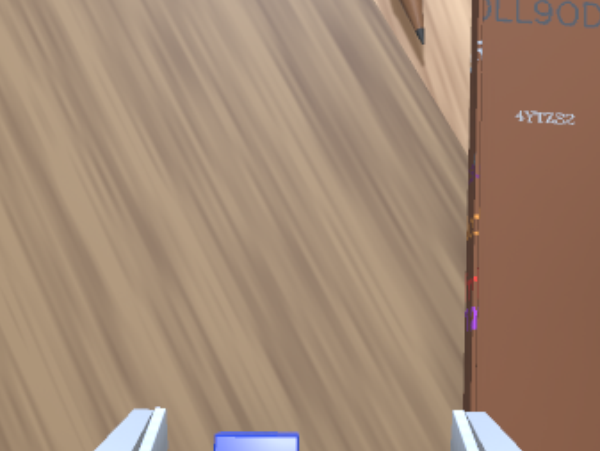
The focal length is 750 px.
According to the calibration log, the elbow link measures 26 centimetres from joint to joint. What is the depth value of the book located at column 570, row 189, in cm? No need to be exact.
19
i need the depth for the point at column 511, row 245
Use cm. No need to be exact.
19
